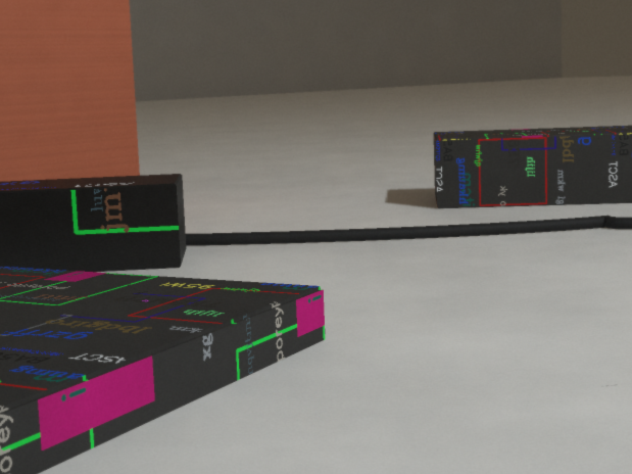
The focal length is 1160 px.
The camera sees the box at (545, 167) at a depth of 63.5 cm.
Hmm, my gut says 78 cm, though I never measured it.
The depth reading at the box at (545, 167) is 63.5 cm.
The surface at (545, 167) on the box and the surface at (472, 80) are 452.9 cm apart.
